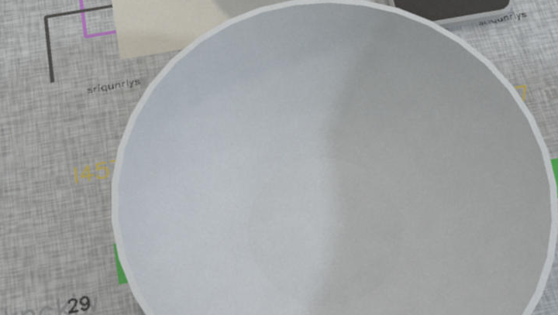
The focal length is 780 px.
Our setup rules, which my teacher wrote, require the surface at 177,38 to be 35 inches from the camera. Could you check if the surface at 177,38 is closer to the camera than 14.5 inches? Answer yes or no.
no
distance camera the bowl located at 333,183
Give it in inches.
16.1
